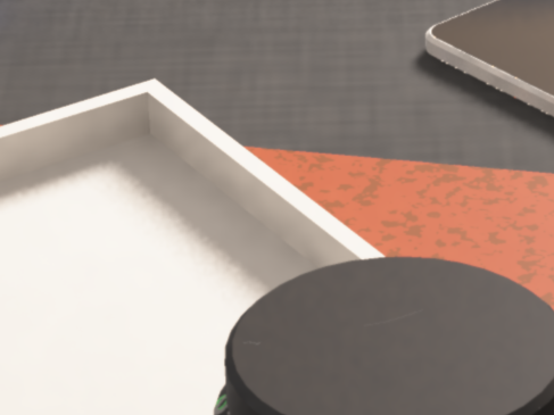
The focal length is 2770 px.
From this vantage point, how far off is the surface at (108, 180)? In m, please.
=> 0.95 m
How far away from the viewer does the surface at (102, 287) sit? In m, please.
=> 0.89 m
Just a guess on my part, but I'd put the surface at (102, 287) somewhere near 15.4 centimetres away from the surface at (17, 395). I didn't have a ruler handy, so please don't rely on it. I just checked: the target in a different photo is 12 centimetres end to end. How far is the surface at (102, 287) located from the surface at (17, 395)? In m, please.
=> 0.064 m
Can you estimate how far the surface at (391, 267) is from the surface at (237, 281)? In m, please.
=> 0.217 m
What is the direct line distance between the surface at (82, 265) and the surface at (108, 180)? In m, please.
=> 0.056 m
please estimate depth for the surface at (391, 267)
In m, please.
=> 0.676 m
